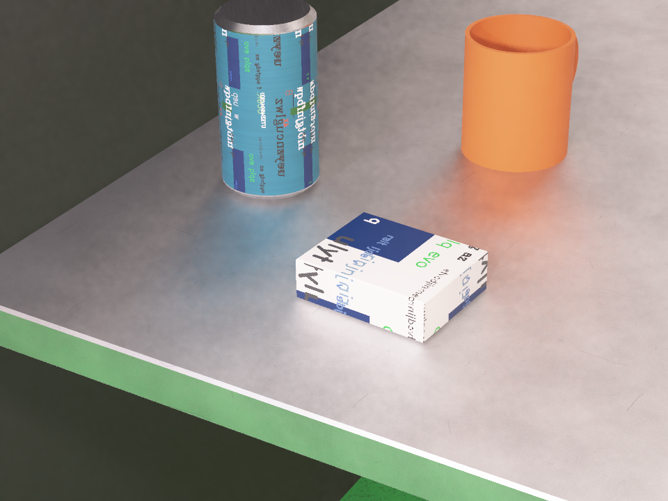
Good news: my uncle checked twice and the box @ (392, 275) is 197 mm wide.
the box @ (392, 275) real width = 197 mm.
